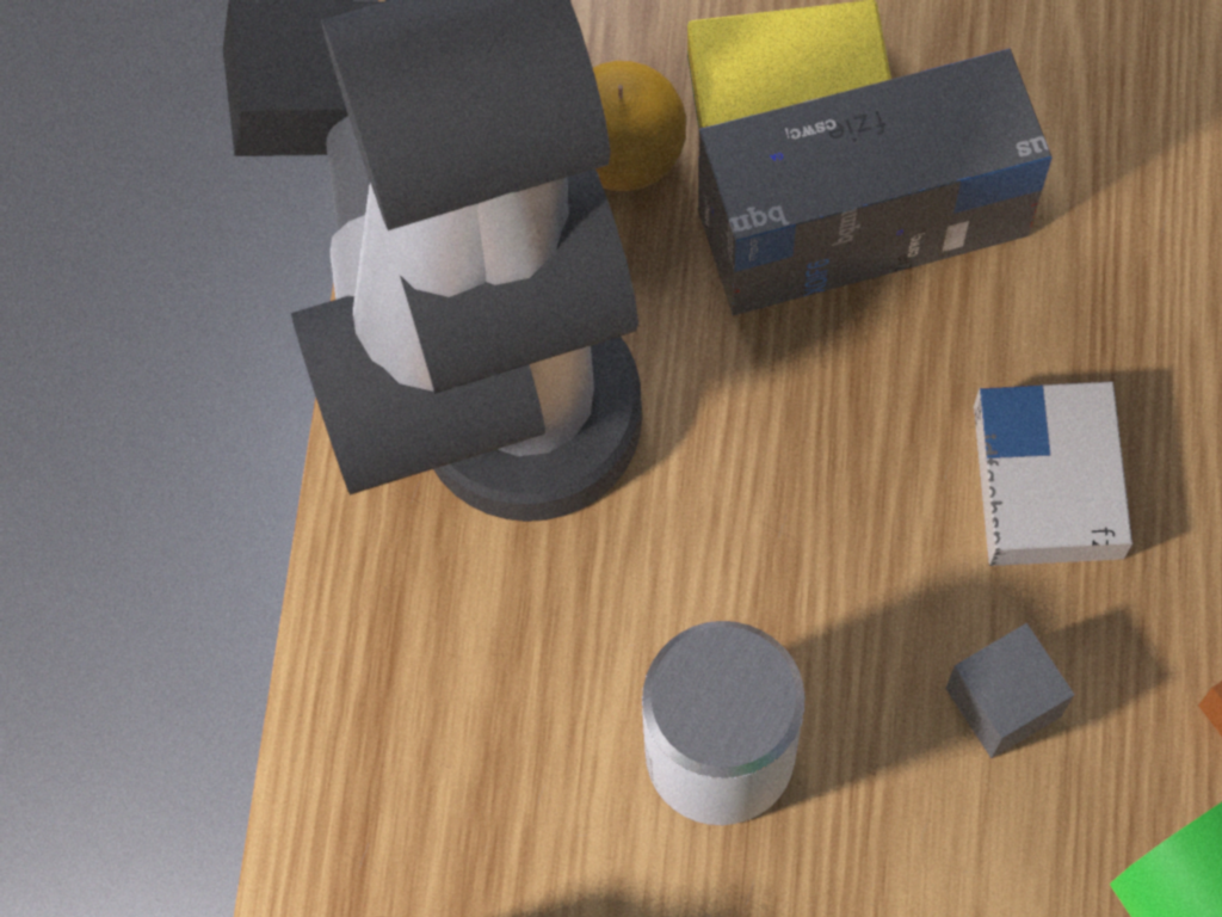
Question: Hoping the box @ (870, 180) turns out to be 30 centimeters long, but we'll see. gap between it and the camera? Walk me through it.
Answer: Physical size ≈ 18.1 cm
Opposite edges: (703, 225), (1042, 134)
Size in pixels = √((1042 - 703)² + (225 - 134)²) = 351 px
Focal length ≈ 2410 px
Distance from the camera = focal length · physical size / size in pixels = 2410 · 18.1 / 351 = 124.3 cm
